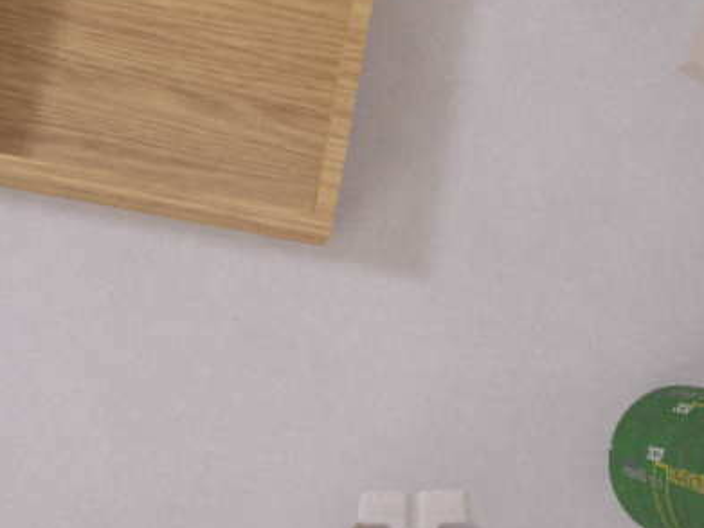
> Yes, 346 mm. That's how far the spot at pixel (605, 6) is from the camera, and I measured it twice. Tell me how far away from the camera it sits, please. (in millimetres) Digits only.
346
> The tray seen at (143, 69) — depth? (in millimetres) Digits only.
323
